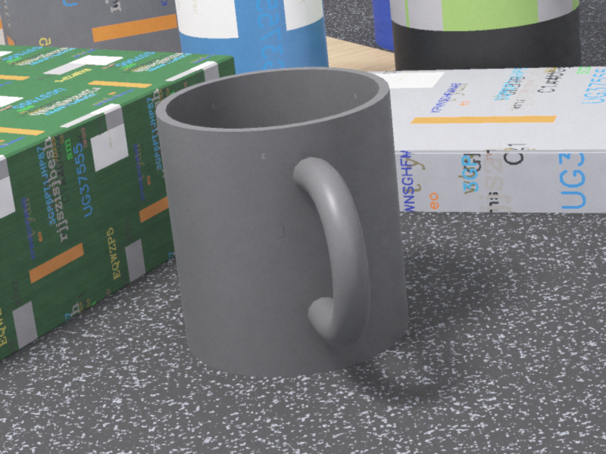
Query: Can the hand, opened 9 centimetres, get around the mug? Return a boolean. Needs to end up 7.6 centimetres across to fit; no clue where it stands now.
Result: True
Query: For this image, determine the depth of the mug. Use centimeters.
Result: 42 centimetres
